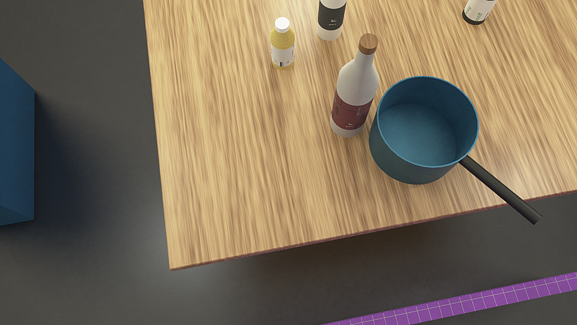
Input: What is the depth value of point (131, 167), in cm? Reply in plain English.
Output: About 163.5 cm from the camera.
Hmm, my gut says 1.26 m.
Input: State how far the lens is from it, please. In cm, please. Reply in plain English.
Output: Looks like 163.5 cm.
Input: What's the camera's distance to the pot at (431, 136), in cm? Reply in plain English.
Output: I'd estimate 98.8 cm.
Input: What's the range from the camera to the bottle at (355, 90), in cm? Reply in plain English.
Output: The depth is 80.8 cm.
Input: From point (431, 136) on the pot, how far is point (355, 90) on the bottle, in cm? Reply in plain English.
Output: About 27.4 cm.
